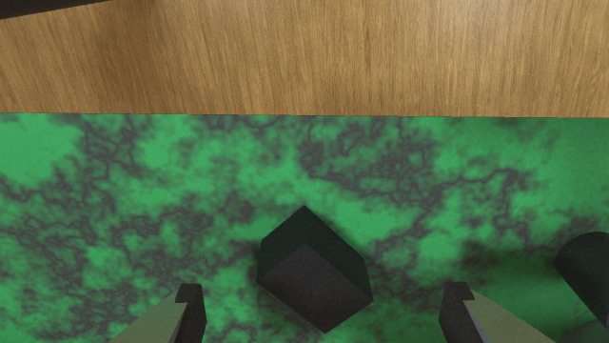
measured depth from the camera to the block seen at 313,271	143 mm
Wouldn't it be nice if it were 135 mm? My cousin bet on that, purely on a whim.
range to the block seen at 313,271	143 mm
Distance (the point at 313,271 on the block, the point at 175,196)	61 mm
